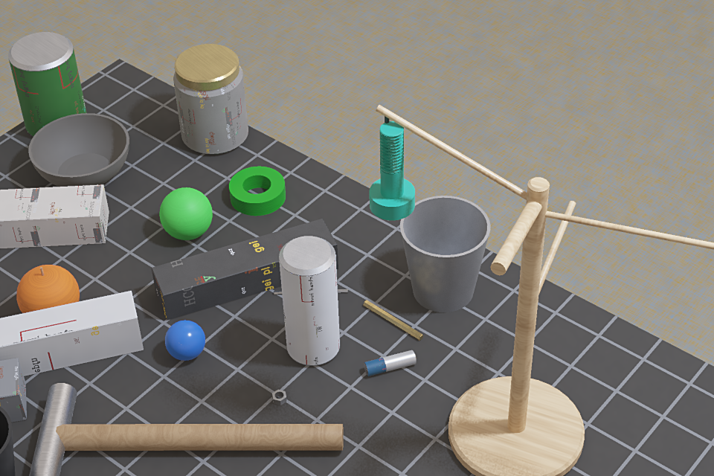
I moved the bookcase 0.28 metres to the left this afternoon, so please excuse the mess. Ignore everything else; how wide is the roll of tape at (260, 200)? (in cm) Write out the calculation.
Depth: about 151.0 cm
Edge pixels: (229, 191), (285, 191)
Apparent size = 285 - 229 = 56 px
Focal length: about 1360 px
Actual size = depth * apparent size / focal length = 151.0 * 56 / 1360 = 6.2 cm
